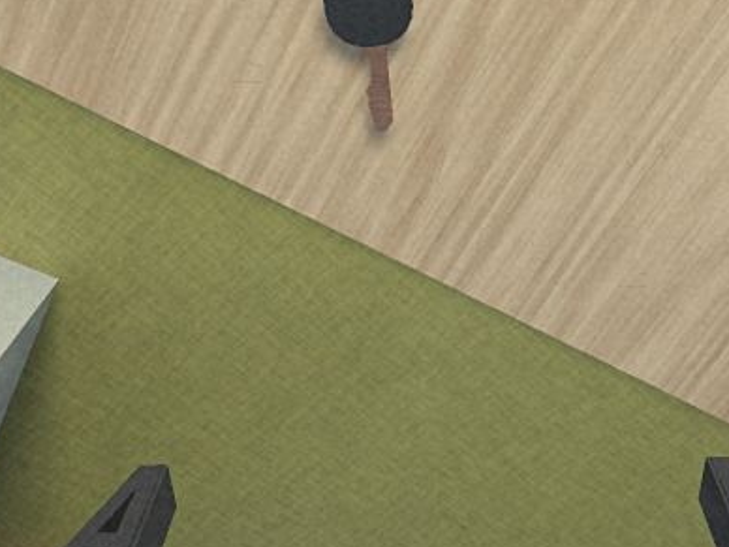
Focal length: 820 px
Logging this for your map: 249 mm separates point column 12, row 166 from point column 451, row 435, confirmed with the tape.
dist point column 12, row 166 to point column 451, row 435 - 249 mm
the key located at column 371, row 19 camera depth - 334 mm
